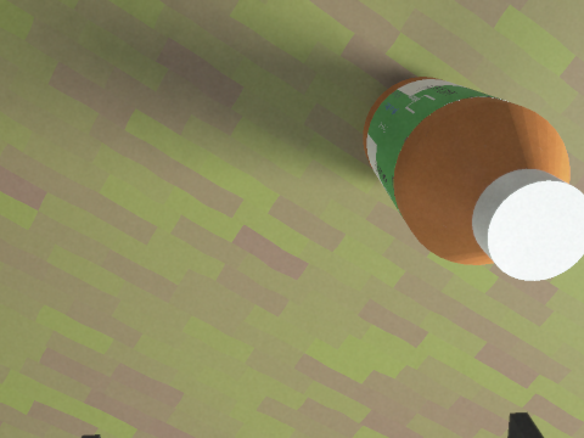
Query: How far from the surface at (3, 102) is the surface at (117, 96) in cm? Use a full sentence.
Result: Measured in 3D, the distance from the surface at (117, 96) to the surface at (3, 102) is 5.9 centimeters.
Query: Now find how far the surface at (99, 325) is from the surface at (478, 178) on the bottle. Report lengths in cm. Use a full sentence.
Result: Going straight from the surface at (478, 178) on the bottle to the surface at (99, 325) covers 24.6 centimeters.
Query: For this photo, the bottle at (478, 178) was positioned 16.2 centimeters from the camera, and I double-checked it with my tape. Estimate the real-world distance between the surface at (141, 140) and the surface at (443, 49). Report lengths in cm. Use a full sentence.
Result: Taking depth into account, the surface at (141, 140) and the surface at (443, 49) are 16.4 centimeters apart.
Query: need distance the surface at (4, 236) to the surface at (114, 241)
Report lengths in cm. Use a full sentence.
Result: From the surface at (4, 236) to the surface at (114, 241) it is 6.1 centimeters.
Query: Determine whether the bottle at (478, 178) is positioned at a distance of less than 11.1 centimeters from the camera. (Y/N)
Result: N
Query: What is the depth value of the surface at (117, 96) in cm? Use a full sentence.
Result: The distance from the camera to the surface at (117, 96) is 27.4 centimeters.
